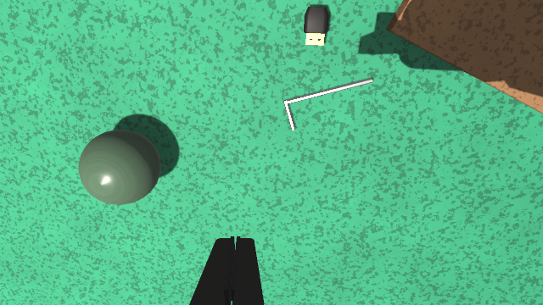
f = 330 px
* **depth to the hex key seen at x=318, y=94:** 0.28 metres
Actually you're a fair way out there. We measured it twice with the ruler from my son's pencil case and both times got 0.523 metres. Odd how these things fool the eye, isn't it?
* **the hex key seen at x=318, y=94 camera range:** 0.523 metres
